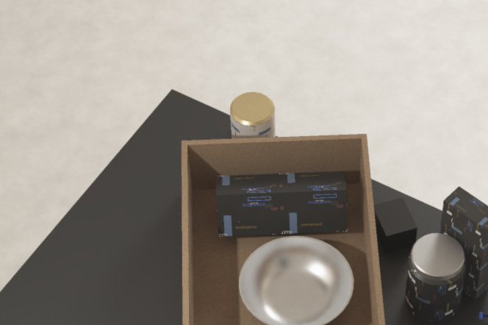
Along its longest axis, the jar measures 0.14 metres.
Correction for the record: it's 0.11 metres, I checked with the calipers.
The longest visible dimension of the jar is 0.11 metres.
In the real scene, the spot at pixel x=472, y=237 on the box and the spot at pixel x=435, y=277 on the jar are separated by 0.06 metres, point to point.
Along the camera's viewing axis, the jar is 1.72 metres out.
